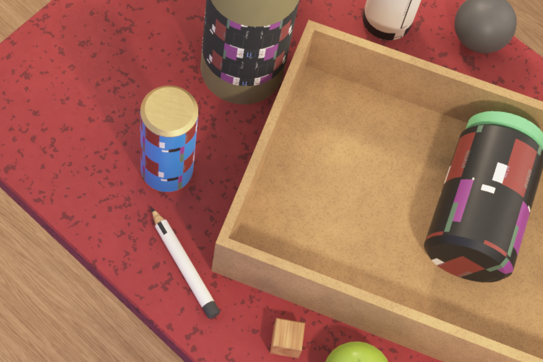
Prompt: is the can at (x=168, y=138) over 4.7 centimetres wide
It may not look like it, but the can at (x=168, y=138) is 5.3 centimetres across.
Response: yes

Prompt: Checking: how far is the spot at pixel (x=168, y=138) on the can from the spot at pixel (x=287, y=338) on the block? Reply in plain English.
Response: I get 22.4 centimetres.

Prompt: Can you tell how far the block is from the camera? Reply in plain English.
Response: It's 114.8 centimetres away.

